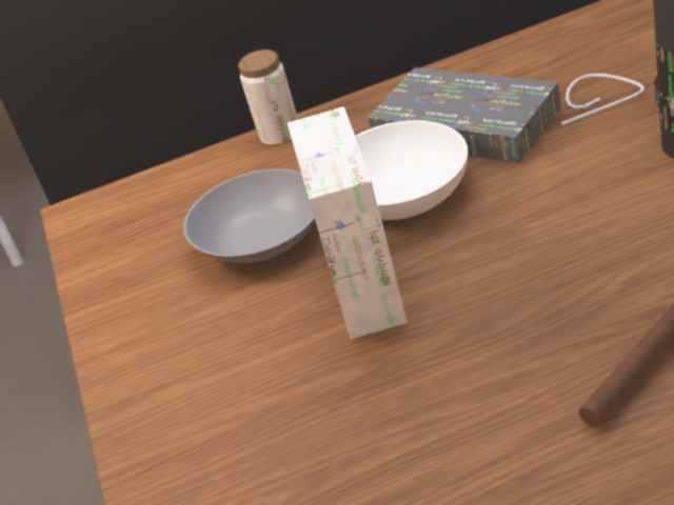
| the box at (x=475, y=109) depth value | 1.521 m. |
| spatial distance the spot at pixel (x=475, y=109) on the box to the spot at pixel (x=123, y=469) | 0.677 m. |
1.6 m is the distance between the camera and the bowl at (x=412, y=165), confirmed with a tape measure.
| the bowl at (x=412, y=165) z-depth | 1.6 m. |
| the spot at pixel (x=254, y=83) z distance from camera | 1.672 m. |
